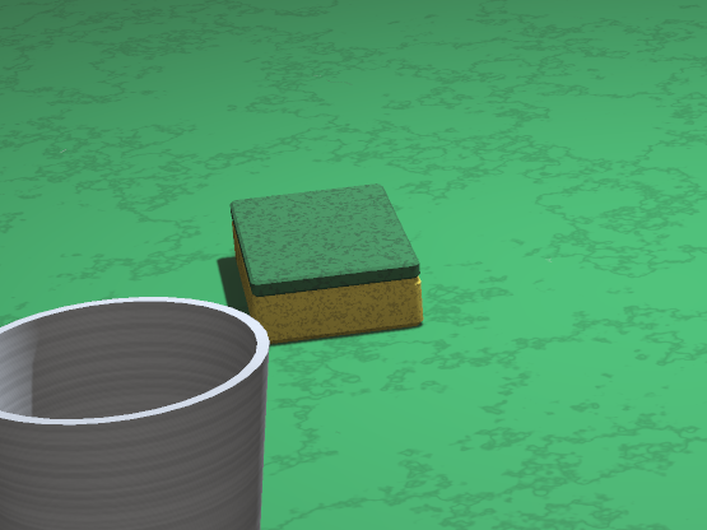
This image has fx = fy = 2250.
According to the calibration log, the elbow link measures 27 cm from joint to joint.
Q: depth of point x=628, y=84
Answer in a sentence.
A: Its depth is about 104.6 cm.
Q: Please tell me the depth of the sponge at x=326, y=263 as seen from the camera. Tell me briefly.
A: 78.7 cm, roughly.
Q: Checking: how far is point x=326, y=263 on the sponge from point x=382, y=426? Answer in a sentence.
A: It comes to 9.1 cm.
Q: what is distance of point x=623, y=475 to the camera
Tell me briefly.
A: 66.9 cm from the camera.
